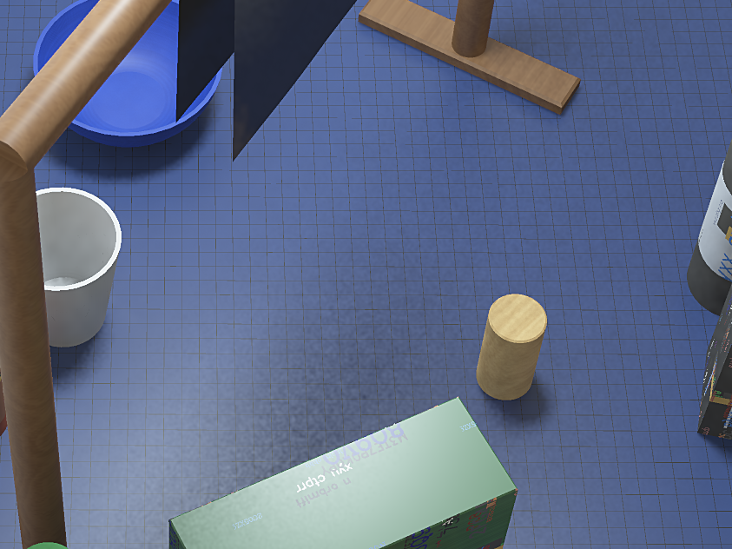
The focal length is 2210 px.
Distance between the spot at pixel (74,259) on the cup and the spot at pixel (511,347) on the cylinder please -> 29 centimetres
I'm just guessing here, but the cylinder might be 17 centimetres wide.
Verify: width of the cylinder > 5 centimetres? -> No
